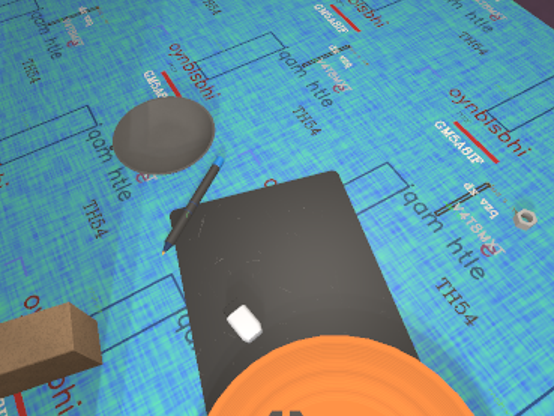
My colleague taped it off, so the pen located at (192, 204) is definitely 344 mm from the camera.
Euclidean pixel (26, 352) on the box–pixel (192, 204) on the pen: 156 mm.
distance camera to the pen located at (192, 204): 344 mm.
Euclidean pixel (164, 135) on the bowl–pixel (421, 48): 282 mm.
